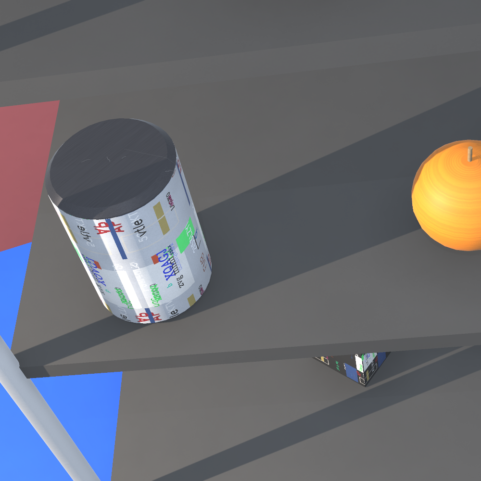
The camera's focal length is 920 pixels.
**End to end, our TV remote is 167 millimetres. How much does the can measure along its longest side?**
126 millimetres.

